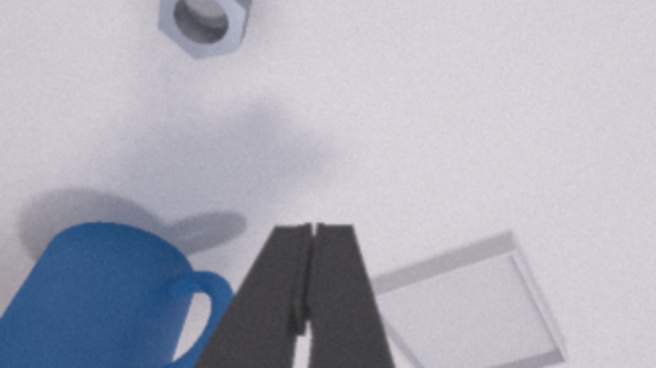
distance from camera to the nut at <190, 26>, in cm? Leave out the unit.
18.2
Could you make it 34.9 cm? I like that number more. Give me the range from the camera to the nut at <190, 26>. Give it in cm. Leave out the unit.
18.2
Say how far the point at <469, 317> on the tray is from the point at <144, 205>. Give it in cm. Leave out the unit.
17.3
